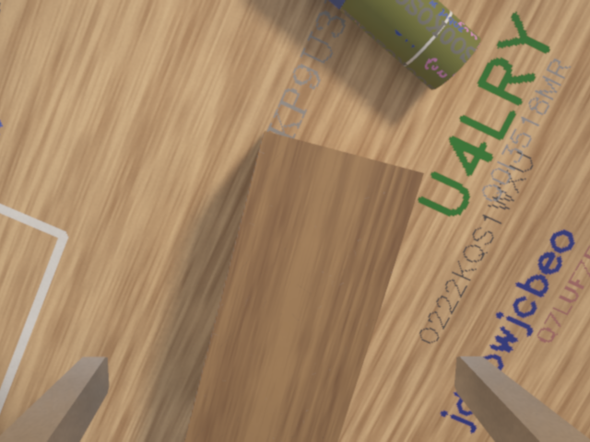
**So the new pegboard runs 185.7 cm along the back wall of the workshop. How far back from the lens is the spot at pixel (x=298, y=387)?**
It's about 14.5 cm away.

